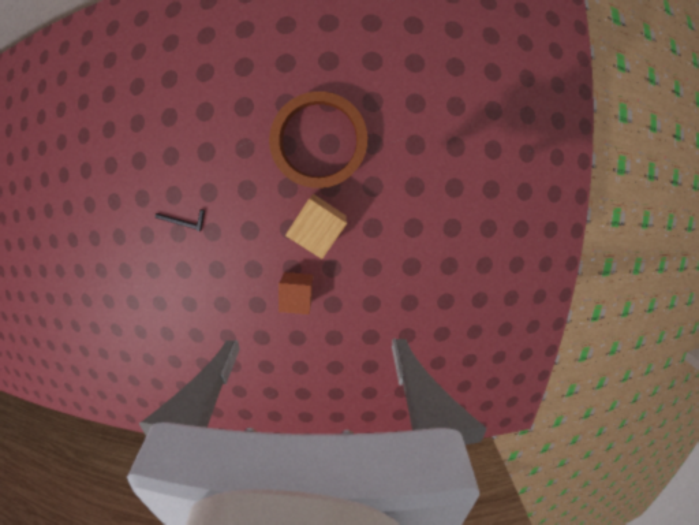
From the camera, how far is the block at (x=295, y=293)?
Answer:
13.7 in.
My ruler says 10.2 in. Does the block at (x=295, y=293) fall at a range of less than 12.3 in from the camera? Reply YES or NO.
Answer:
YES.
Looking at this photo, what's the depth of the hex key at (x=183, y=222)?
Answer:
10.2 in.
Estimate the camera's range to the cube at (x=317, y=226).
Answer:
9.3 in.
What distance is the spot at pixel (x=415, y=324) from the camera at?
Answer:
11.8 in.
